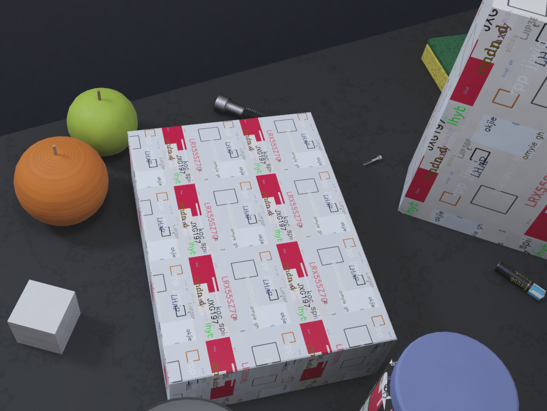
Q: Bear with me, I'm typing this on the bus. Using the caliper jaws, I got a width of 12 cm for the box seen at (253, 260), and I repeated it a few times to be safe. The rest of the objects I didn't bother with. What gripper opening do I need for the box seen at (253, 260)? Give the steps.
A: True size ~ 12.0 cm (as stated)
There's nothing to calculate: the width is 12.0 cm.
